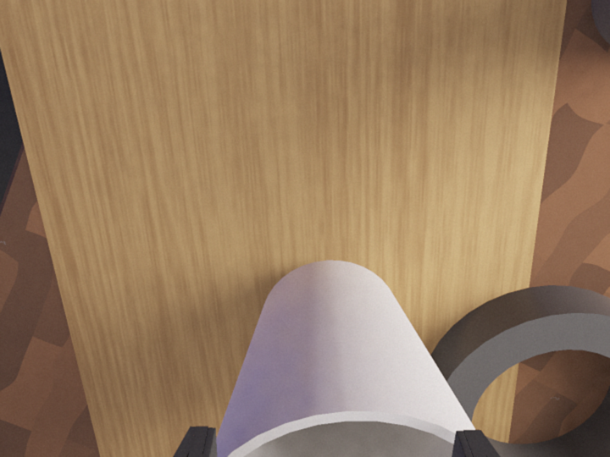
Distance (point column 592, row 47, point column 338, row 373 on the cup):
160 mm
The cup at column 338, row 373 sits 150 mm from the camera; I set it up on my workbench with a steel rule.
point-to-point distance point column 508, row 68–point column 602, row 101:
41 mm
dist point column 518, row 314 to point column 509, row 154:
68 mm
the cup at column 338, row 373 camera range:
150 mm
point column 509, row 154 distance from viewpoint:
223 mm
